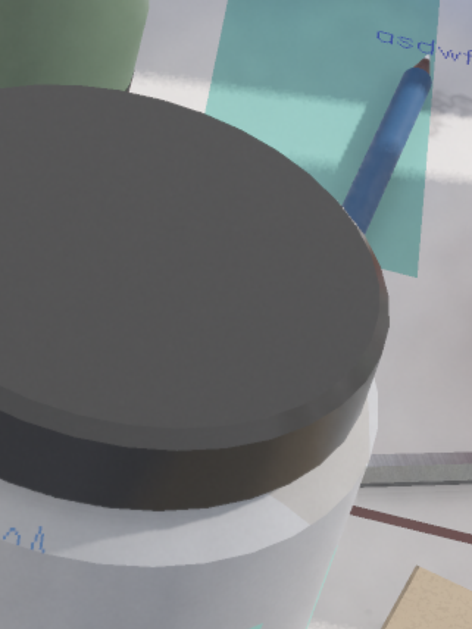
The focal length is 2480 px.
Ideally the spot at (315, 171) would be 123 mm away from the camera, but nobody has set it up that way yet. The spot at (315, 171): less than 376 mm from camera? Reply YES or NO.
NO
